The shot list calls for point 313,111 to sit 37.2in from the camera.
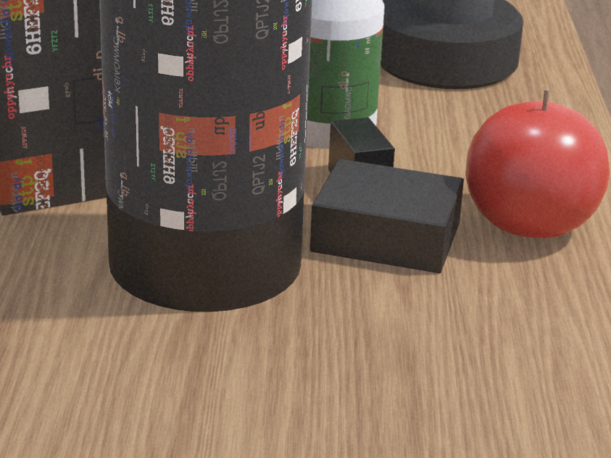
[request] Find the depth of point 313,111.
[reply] I'd estimate 29.6in.
